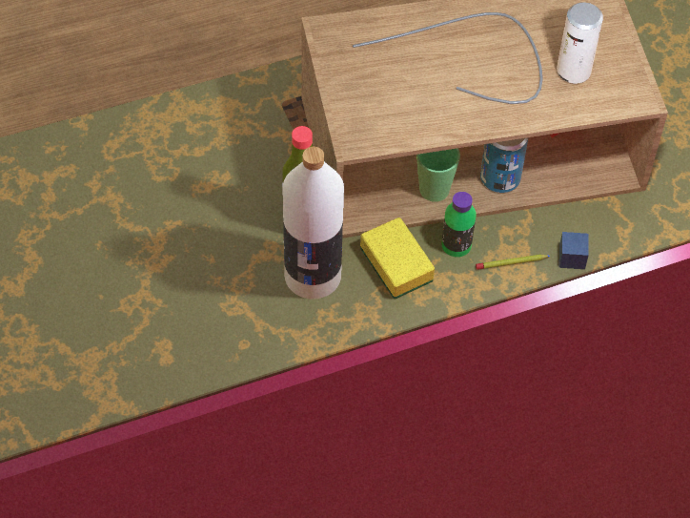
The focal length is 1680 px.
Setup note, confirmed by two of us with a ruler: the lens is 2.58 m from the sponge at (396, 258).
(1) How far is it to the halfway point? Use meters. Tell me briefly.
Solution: That comes to 1.29 m.
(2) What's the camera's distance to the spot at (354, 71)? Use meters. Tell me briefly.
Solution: 2.57 m.
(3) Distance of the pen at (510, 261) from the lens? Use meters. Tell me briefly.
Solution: It's 2.62 m away.
